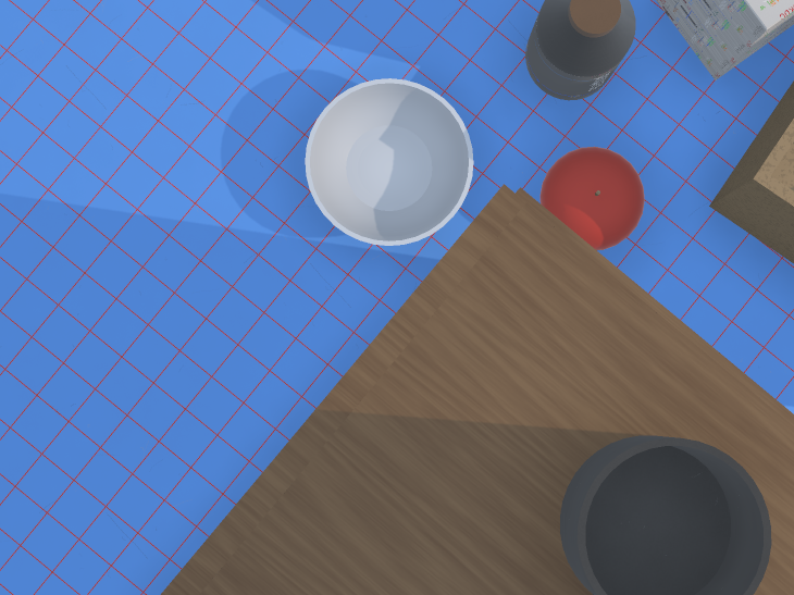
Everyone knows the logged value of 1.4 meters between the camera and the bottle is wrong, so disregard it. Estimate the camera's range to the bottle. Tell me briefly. Close to 1.29 meters.
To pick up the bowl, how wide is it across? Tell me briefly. Somewhere near 0.11 meters.
